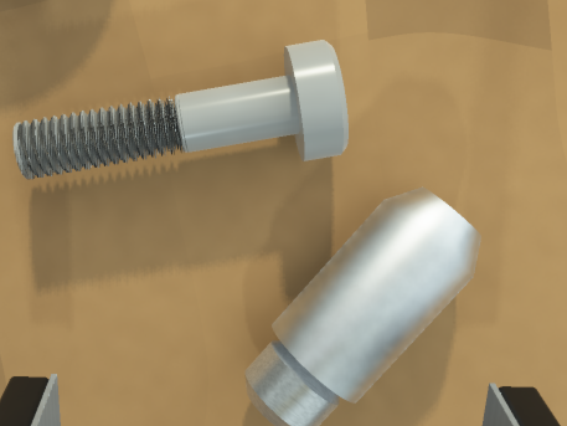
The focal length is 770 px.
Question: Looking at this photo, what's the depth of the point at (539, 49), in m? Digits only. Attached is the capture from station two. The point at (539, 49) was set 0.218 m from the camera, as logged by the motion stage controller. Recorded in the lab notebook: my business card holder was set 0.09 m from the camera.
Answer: 0.218

